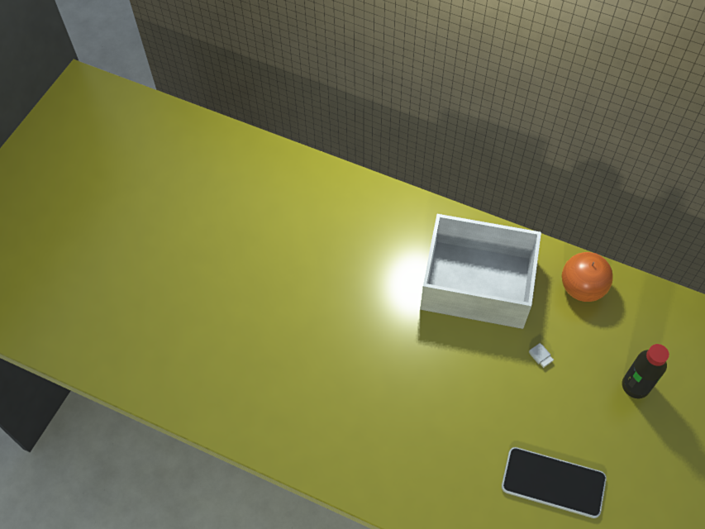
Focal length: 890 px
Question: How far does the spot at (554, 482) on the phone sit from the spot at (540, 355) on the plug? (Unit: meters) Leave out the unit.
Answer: 0.21

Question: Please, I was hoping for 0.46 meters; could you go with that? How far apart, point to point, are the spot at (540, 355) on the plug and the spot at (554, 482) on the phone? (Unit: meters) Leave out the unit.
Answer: 0.21

